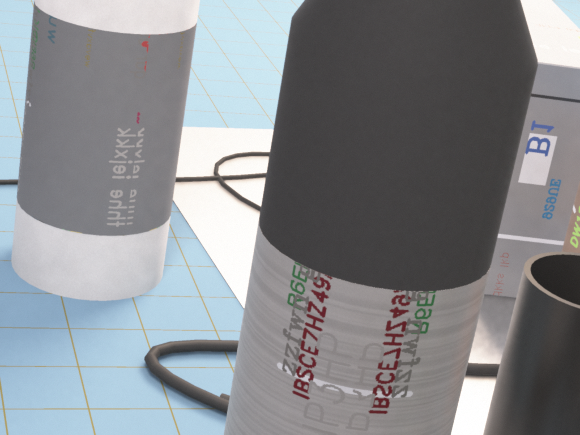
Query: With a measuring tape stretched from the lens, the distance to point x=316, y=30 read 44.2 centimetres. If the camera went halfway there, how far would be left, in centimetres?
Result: 22.1 cm
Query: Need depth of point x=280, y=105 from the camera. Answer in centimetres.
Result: 46.7 cm
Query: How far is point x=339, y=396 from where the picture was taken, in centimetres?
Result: 47 cm
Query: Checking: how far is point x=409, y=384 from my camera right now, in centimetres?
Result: 47.2 cm
